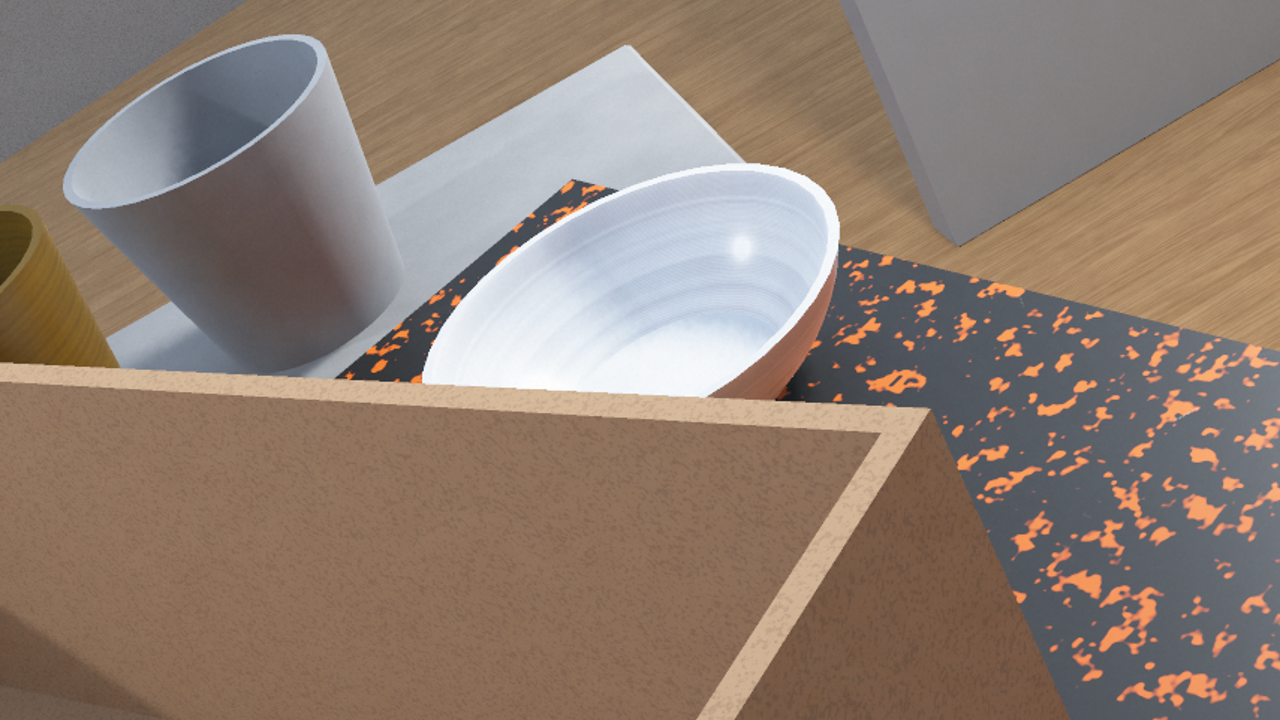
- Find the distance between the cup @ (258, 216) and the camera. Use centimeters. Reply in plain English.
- About 62.1 centimetres from the camera.
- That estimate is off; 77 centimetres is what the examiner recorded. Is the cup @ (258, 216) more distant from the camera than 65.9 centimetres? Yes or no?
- yes
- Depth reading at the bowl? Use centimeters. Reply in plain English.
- It's 72.9 centimetres away.
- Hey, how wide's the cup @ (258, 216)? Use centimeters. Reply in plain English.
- 9.4 centimetres
